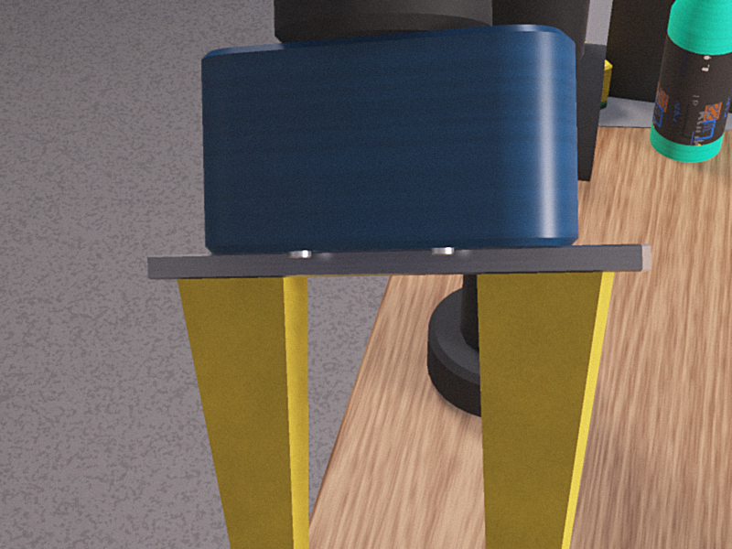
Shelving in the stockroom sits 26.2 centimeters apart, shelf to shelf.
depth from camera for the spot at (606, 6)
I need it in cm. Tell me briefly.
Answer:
About 110.5 centimeters from the camera.
